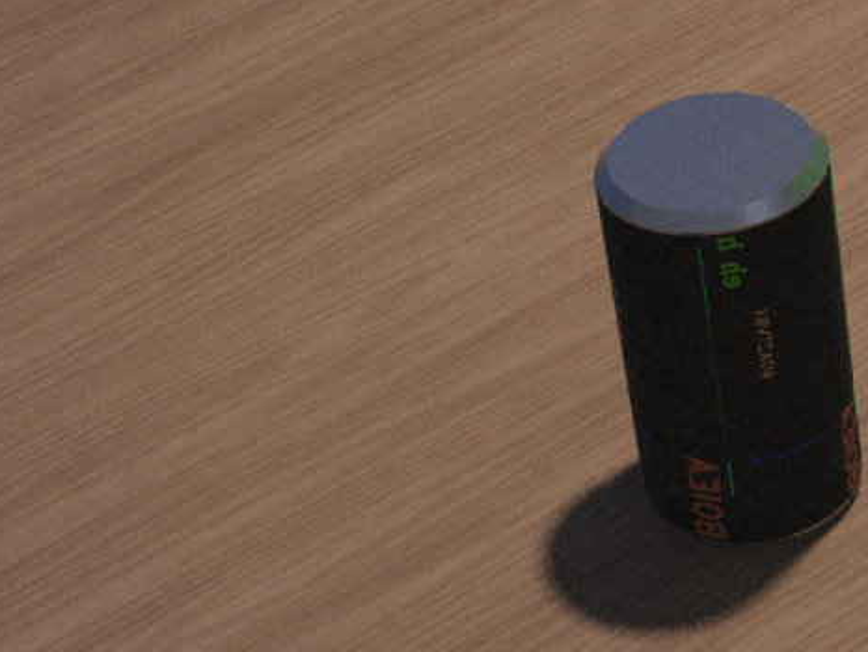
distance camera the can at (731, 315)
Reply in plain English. Around 81.7 centimetres.
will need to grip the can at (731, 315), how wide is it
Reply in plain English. That'd be about 6.4 centimetres.
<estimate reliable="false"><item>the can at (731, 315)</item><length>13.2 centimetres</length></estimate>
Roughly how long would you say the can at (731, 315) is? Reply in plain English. Roughly 13.3 centimetres.
